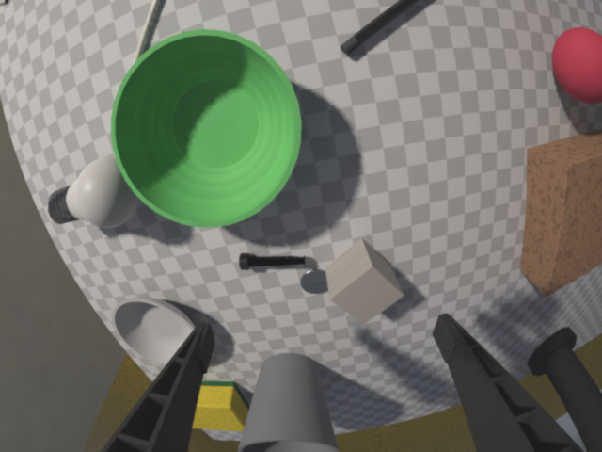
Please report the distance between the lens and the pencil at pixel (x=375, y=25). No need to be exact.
roughly 0.13 meters
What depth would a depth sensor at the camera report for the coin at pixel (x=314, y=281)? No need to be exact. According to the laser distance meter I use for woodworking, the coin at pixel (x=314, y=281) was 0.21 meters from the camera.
0.21 meters
